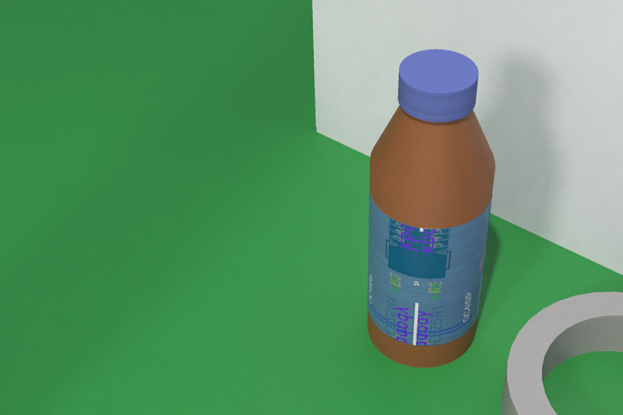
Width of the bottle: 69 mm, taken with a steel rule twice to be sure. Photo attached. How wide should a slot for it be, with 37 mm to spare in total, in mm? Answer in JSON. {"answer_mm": 106}
